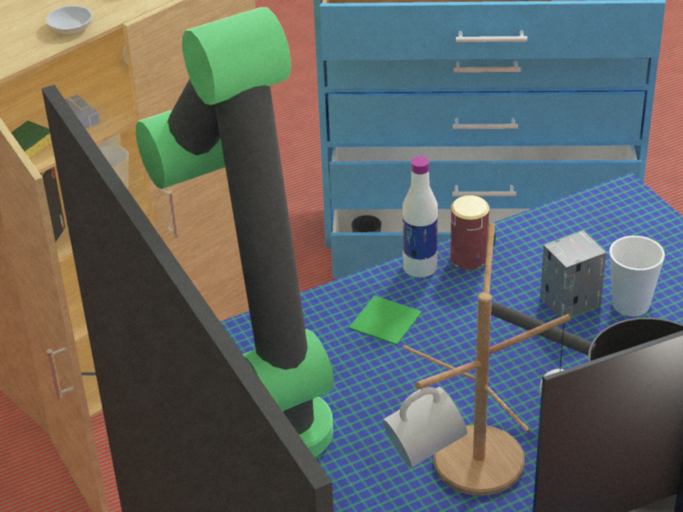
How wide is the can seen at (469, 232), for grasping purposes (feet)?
Roughly 0.2 ft.
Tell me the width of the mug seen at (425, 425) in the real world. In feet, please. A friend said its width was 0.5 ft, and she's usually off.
About 0.3 ft.
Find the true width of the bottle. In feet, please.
Roughly 0.2 ft.
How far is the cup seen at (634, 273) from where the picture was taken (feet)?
The depth is 8.1 ft.
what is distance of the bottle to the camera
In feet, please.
About 8.4 ft from the camera.
